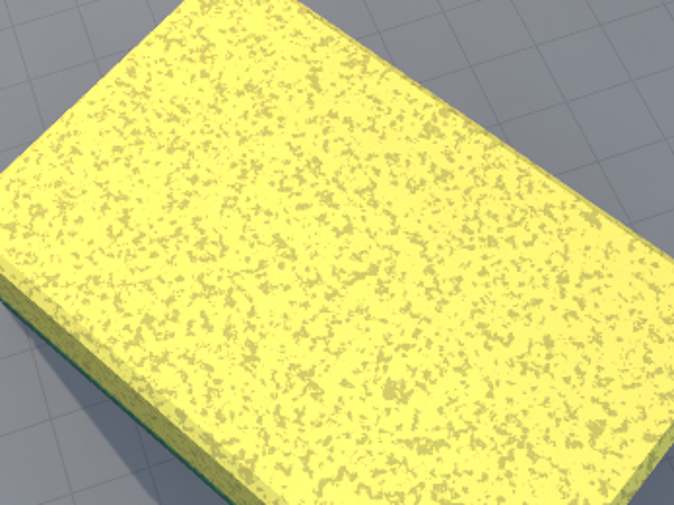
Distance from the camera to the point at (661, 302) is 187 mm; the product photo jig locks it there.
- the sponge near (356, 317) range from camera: 185 mm
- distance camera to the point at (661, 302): 187 mm
